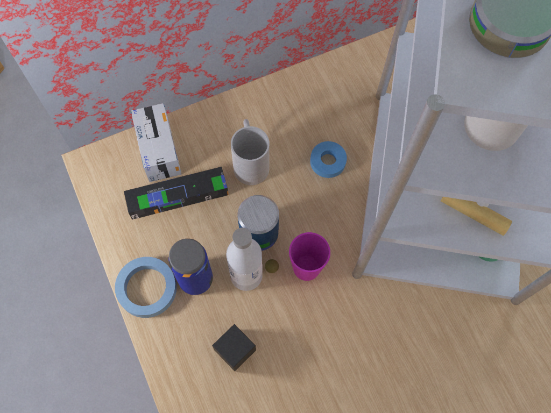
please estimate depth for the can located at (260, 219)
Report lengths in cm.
122.1
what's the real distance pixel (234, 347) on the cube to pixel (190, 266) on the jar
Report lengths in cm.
16.9
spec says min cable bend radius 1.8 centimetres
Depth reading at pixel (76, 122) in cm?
165.9
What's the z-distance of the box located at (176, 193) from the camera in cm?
131.3
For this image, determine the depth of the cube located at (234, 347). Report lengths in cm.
119.8
